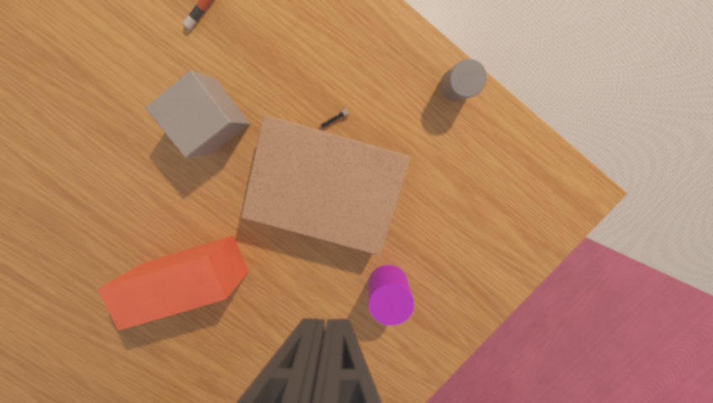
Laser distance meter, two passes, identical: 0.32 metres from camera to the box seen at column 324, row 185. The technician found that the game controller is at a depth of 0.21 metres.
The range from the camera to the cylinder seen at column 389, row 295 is 0.33 metres.
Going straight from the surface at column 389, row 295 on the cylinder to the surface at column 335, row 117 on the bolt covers 0.19 metres.
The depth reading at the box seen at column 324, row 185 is 0.32 metres.
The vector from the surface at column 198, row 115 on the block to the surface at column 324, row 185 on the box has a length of 0.13 metres.
